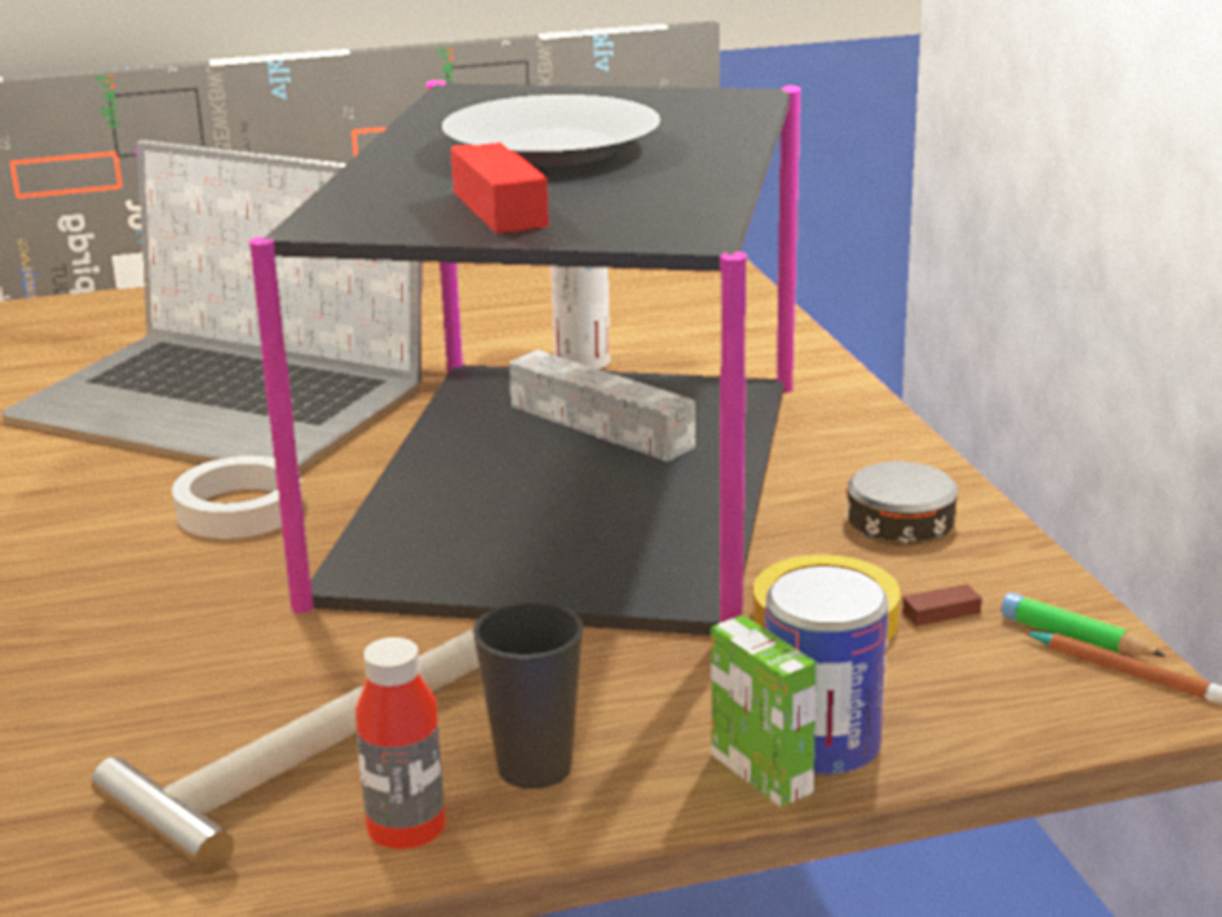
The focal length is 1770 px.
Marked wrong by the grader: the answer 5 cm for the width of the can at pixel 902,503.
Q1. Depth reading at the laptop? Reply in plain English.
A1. The depth of the laptop is 174 cm.

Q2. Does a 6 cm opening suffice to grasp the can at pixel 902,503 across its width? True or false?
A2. False.

